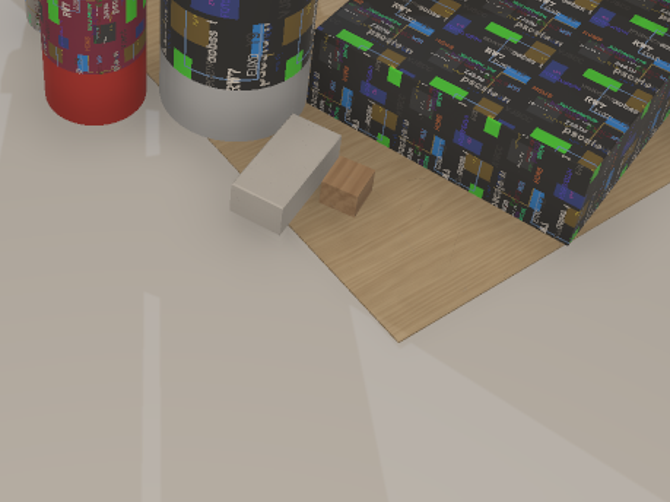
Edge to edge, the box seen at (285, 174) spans 36mm.
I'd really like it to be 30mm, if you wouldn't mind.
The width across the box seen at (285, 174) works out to 36mm.
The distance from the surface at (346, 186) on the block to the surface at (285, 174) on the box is 34mm.
